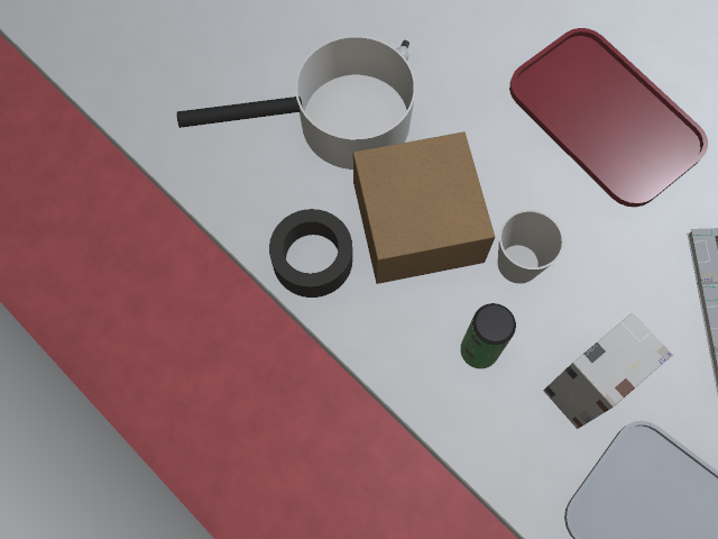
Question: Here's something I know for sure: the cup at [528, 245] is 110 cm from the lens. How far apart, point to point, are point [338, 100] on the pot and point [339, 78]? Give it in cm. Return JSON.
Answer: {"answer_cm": 4}

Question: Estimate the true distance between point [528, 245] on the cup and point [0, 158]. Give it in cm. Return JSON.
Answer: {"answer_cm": 130}

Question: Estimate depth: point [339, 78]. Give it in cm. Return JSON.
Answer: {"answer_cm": 120}

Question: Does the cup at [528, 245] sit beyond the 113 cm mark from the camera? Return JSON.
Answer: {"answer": false}

